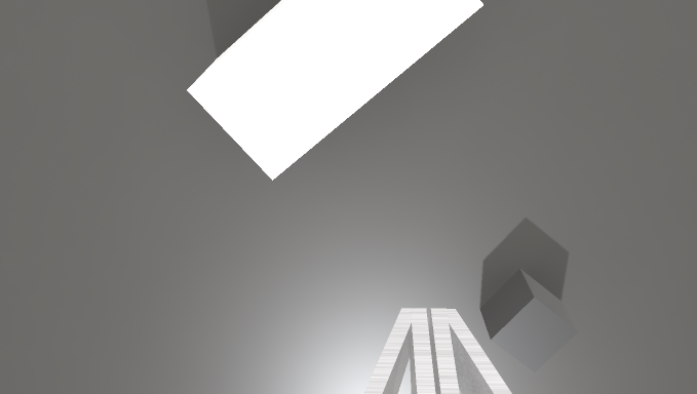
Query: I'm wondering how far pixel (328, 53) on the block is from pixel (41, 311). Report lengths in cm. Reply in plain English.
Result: Close to 16.6 centimeters.
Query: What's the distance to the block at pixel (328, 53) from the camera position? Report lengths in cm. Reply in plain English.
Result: It's roughly 19.7 centimeters from the lens.
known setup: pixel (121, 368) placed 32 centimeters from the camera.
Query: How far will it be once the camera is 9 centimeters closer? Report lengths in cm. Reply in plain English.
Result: It works out to 23 centimeters.
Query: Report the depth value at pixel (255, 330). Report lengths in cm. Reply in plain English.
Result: 31.3 centimeters from the camera.
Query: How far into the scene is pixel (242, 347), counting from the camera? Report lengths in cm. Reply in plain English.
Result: Depth: 31.6 centimeters.
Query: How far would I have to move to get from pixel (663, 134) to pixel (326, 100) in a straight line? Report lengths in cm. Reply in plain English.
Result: Straight line: 14.5 centimeters.
